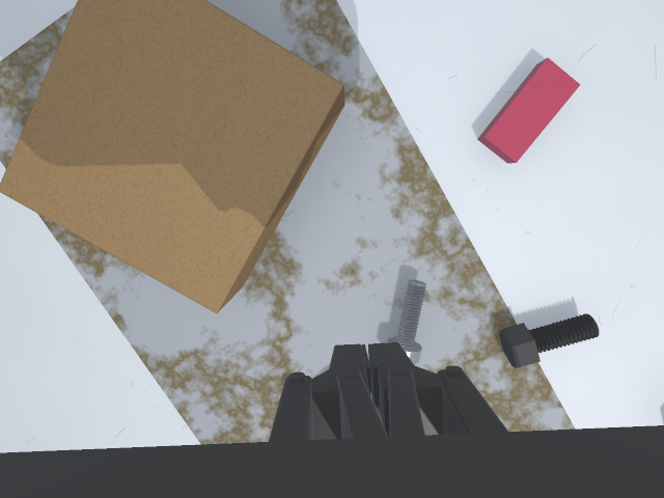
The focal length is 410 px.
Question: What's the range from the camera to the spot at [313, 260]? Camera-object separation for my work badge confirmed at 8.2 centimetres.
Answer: 27.1 centimetres

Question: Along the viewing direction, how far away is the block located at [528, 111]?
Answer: 23.8 centimetres

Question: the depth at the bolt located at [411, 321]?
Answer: 26 centimetres

